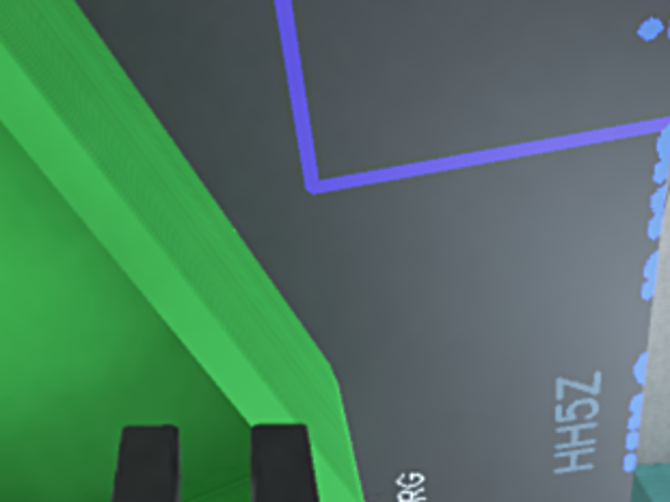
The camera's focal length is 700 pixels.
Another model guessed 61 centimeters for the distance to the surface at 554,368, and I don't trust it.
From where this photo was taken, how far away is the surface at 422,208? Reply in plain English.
Approximately 16.6 centimeters.
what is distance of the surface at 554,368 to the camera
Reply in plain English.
20.2 centimeters or so.
